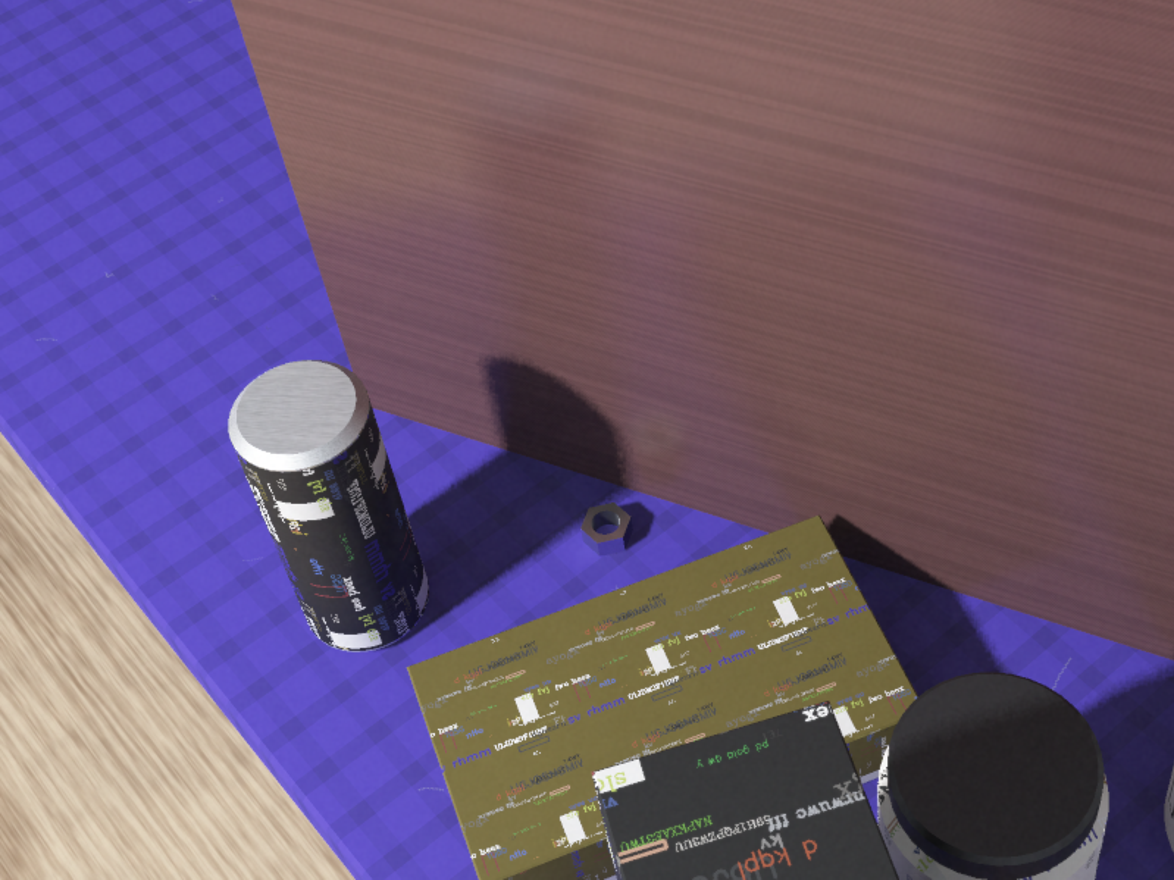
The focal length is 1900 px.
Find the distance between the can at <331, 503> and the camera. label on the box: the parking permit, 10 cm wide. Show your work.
True size ≈ 5.1 cm
Edge pixels: (267, 527), (396, 484)
Size in pixels = √((396 − 267)² + (527 − 484)²) = 136 px
Depth = focal length × true size ÷ size in pixels = 1900 × 5.1 ÷ 136 = 71.2 cm
